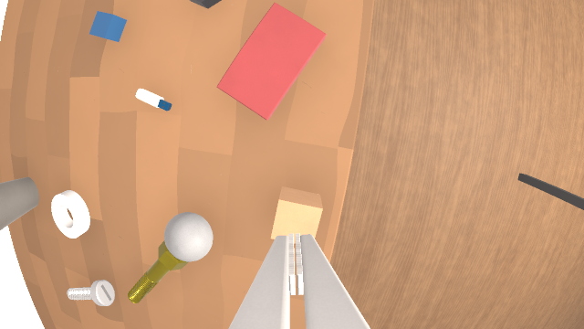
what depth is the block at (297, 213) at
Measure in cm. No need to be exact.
24 cm
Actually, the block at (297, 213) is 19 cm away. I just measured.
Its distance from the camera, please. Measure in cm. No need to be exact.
19 cm
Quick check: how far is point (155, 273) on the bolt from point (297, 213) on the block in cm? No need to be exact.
15 cm
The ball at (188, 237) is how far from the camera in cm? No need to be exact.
19 cm
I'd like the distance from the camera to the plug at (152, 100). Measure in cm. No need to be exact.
20 cm
